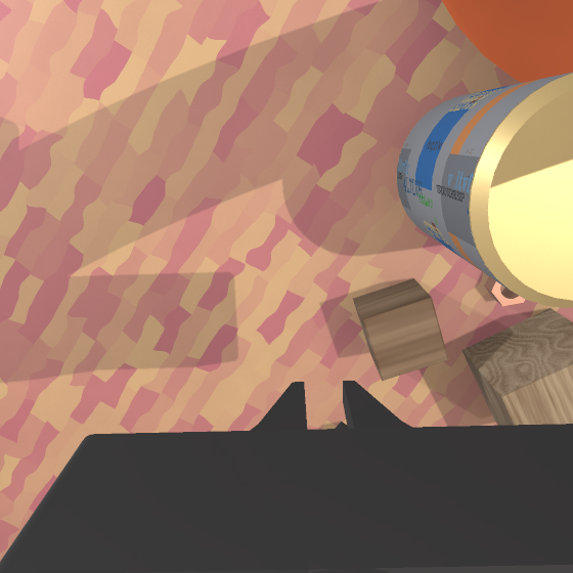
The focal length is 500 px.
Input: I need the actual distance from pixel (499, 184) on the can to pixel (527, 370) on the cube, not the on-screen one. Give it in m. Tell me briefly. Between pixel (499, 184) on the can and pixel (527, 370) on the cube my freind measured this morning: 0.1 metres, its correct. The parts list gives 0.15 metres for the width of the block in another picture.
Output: From what you told me, 0.1 metres.
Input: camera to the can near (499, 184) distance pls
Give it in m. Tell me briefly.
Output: The depth is 0.12 metres.
